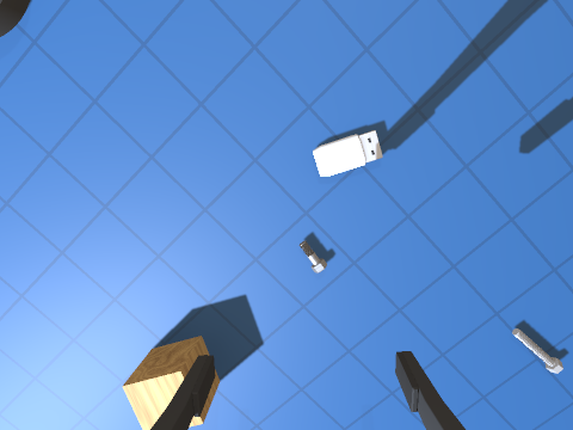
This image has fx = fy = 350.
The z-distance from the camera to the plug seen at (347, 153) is 8.7 inches.
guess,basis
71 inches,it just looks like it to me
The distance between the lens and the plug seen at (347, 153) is 8.7 inches.
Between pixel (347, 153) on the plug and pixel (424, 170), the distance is 2.1 inches.
